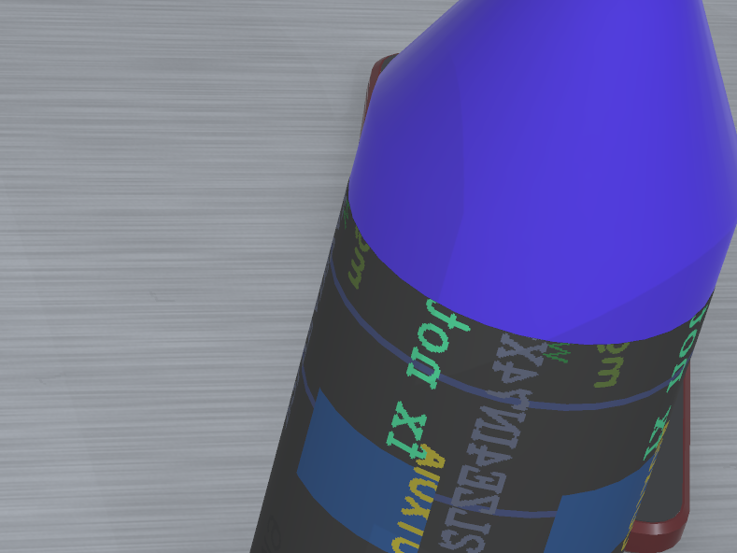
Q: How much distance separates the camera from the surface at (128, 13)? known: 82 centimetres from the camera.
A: 82 centimetres
